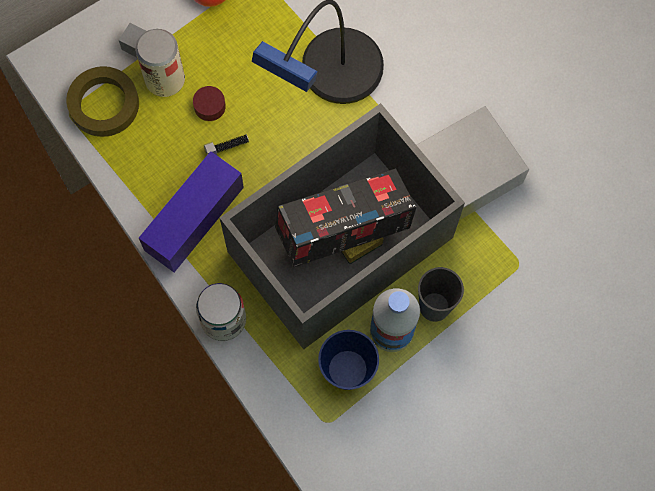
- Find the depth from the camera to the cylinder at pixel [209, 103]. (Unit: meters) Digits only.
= 2.06
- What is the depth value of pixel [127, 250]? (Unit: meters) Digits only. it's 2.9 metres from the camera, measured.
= 2.9
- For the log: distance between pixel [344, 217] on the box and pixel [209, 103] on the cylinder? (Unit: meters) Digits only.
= 0.35
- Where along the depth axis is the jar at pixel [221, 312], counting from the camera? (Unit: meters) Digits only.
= 1.88
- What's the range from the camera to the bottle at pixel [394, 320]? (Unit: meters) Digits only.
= 1.83
